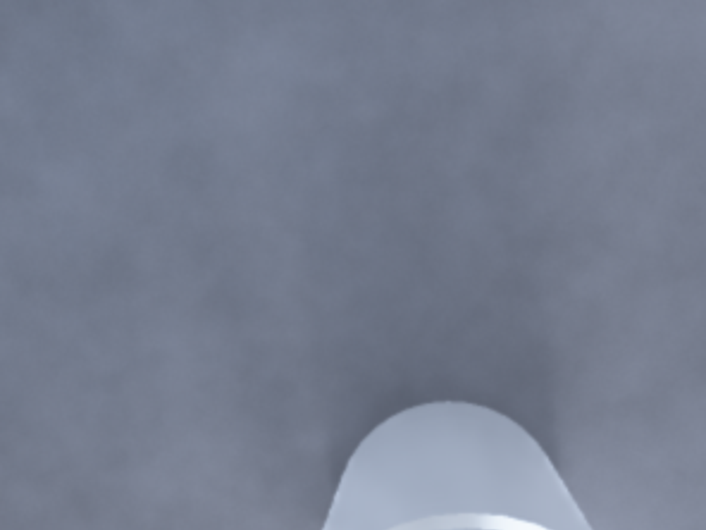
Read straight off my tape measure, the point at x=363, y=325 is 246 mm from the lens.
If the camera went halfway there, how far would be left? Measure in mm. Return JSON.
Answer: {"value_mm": 123}
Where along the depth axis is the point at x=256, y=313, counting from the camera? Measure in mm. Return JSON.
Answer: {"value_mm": 249}
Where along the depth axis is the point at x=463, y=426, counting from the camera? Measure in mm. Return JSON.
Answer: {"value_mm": 208}
